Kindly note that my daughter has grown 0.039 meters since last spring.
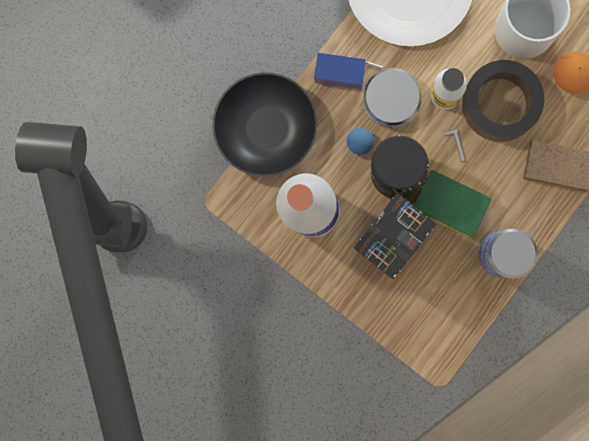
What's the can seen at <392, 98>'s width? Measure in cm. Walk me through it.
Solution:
Distance from the camera ~ 138.8 cm
Edge pixels: (364, 98), (421, 98)
Size in pixels = 421 - 364 = 57 px
Focal length ~ 960 px
Physical size = distance from the camera * size in pixels / focal length = 138.8 * 57 / 960 = 8.2 cm
